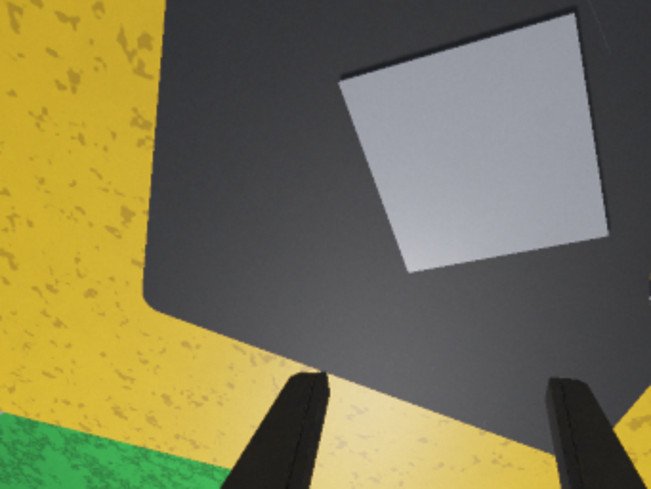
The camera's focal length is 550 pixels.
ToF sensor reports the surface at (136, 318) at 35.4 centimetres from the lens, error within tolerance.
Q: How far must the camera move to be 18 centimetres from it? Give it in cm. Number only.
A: 17.4
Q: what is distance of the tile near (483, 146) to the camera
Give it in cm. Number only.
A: 23.1
